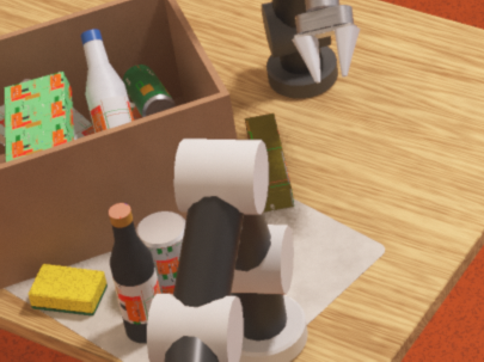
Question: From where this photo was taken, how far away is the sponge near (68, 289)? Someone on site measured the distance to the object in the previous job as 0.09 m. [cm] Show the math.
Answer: Actual size ~ 10.4 cm
Edges: (32, 285), (103, 294)
Size in pixels = sqrt((103 - 32)**2 + (294 - 285)**2) = 72 px
Focal length ~ 1990 px
Distance from the camera = focal length * actual size / size in pixels = 1990 * 10.4 / 72 = 287.4 cm
